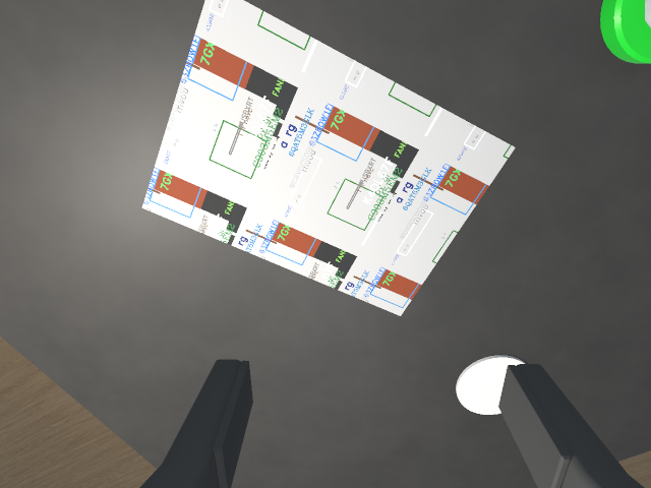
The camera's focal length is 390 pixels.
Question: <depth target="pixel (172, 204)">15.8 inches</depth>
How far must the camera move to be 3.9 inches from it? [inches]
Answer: It works out to 11.9 inches.

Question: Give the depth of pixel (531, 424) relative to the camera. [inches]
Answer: Depth: 3.3 inches.

